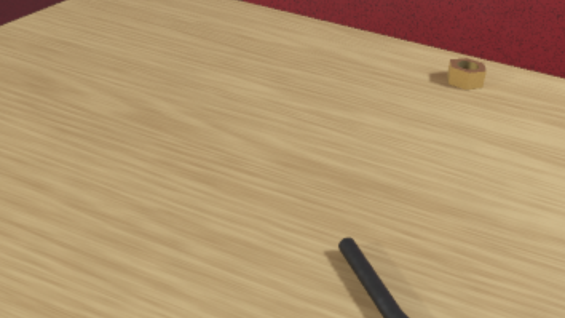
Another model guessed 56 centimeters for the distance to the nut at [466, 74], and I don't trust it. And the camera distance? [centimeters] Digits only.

42

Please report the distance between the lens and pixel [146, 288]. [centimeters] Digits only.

26

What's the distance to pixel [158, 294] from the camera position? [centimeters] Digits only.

25.7

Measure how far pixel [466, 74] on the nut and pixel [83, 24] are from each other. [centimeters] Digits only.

22.4

